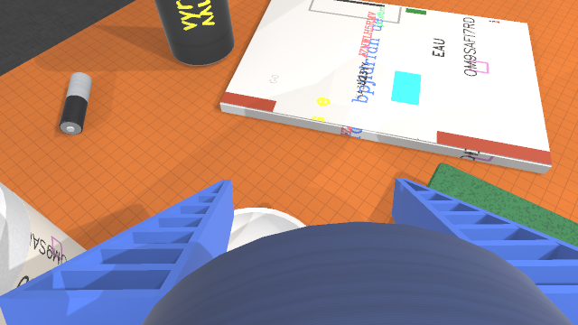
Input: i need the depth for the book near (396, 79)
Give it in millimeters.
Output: About 275 mm
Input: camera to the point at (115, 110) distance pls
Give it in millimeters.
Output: About 272 mm
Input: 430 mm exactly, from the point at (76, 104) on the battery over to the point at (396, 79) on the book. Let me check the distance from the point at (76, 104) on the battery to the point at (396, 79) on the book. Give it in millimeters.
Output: 430 mm
